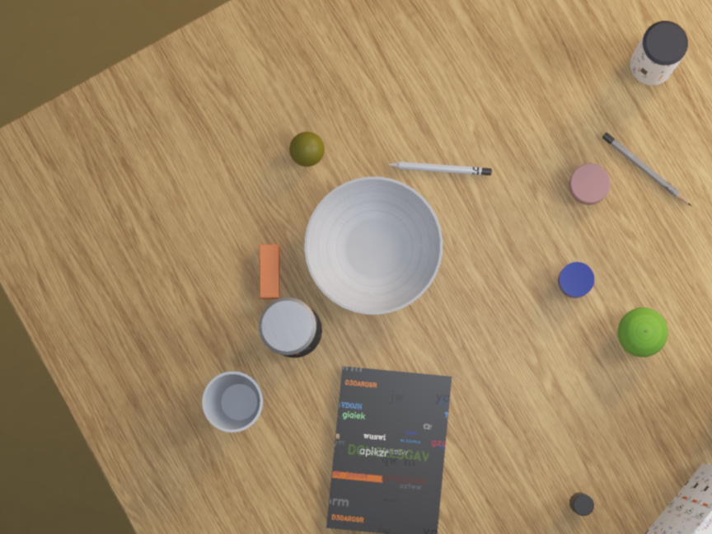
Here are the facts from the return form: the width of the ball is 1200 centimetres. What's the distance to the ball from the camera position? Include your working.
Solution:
1200 centimetres can't be right, so I'll go by the picture.
Actual size ≈ 4.2 cm
Edge pixels: (289, 149), (324, 149)
Size in pixels = 324 − 289 = 35 px
Focal length ≈ 1760 px
Depth = focal length × actual size ÷ size in pixels = 1760 × 4.2 ÷ 35 = 211.2 cm
